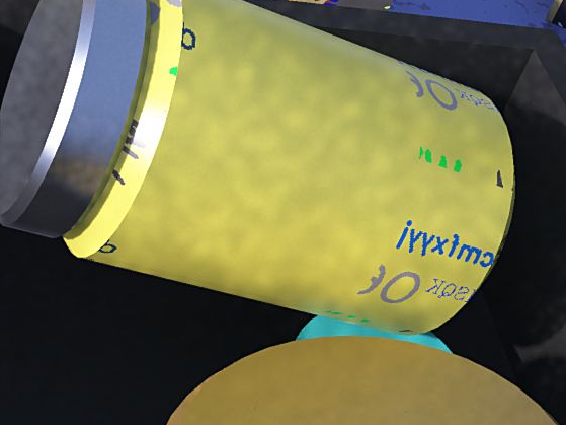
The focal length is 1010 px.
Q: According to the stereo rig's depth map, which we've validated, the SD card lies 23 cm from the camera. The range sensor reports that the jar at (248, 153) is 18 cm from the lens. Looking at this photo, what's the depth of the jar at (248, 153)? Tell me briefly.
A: I'll go with the given 18 cm.
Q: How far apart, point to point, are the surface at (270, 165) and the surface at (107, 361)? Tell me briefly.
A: Straight line: 8 cm.
